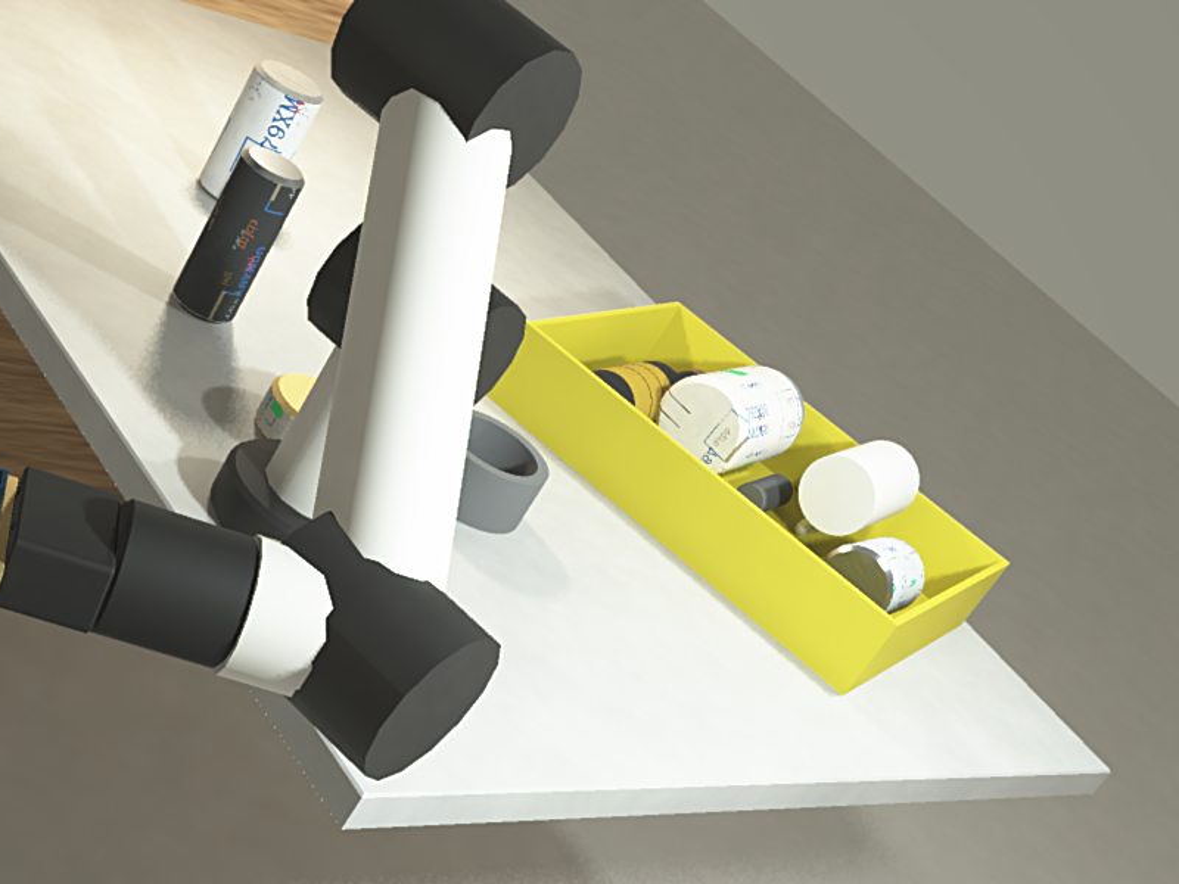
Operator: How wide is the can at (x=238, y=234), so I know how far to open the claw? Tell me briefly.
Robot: Around 0.05 m across.
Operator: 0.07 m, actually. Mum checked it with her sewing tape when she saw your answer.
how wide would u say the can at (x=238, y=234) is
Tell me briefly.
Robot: 0.07 m wide.
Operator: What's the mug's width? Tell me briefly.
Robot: 0.09 m
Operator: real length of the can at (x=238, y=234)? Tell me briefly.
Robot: 0.19 m.
